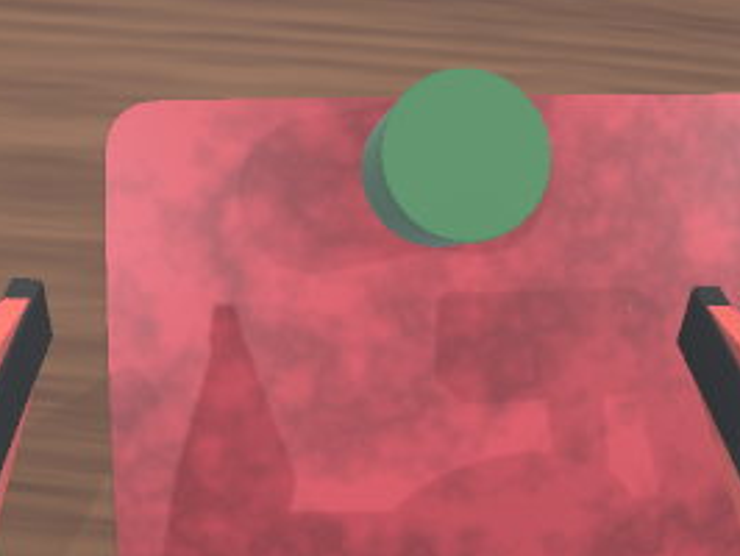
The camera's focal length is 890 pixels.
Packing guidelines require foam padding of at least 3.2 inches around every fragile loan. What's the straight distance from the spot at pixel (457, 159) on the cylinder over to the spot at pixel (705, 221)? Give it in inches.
4 inches
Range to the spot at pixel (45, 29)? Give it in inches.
9.6 inches
